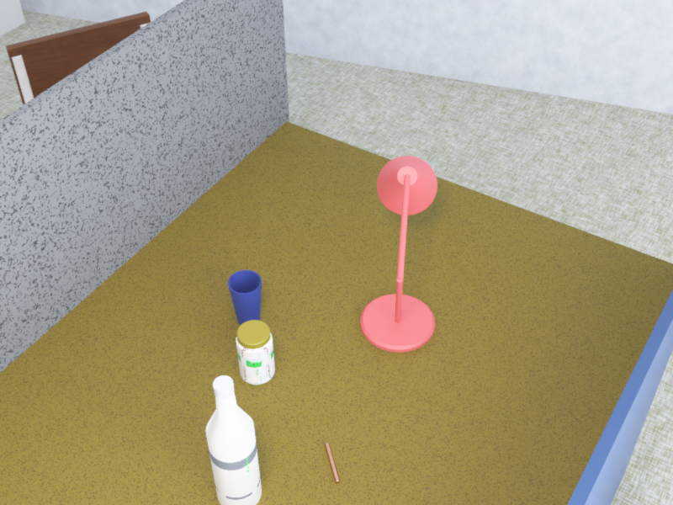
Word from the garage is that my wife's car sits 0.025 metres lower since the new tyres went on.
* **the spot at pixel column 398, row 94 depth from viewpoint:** 3.84 metres
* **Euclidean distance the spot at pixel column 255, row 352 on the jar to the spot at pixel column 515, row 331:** 0.54 metres
